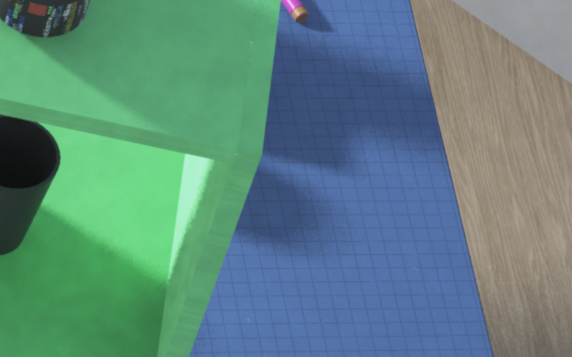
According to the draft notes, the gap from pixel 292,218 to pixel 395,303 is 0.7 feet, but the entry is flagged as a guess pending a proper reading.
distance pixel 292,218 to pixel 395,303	0.4 feet
